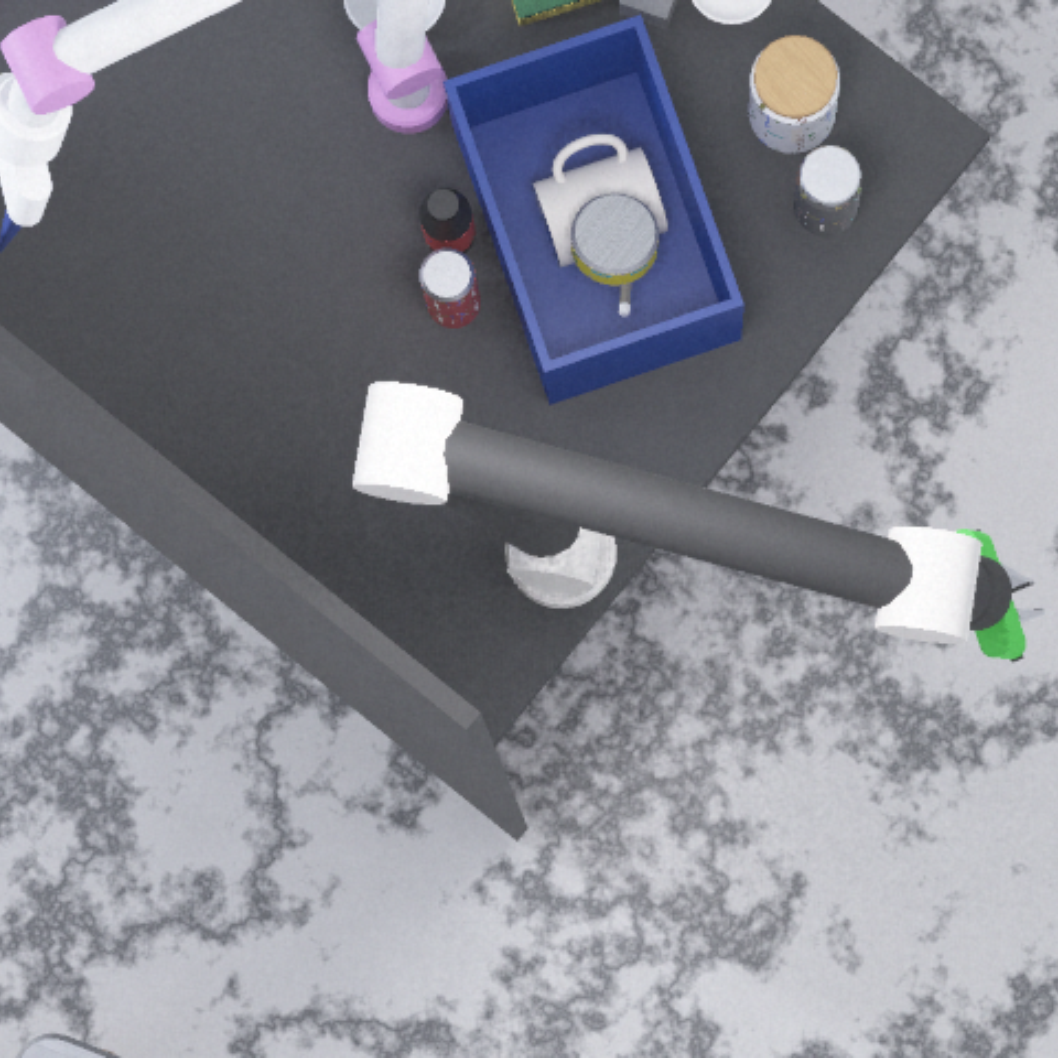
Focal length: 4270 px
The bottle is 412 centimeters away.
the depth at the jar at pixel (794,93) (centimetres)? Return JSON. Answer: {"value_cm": 411}
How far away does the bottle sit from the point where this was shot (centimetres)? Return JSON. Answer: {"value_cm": 412}
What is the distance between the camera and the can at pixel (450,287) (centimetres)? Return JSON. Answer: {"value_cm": 409}
